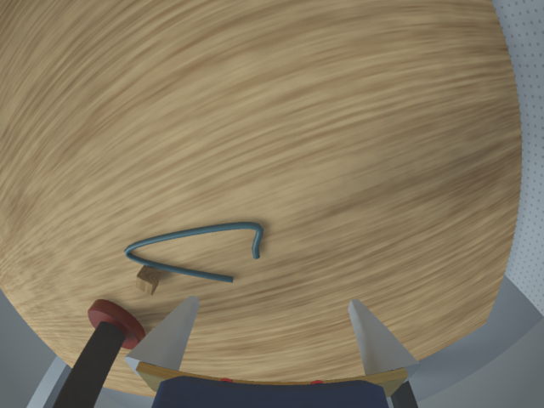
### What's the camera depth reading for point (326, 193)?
174 millimetres

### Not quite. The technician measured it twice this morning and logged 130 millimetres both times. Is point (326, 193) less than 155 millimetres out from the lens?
yes

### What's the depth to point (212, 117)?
114 millimetres

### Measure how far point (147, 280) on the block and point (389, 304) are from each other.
193 millimetres

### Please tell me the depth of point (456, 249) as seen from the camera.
146 millimetres

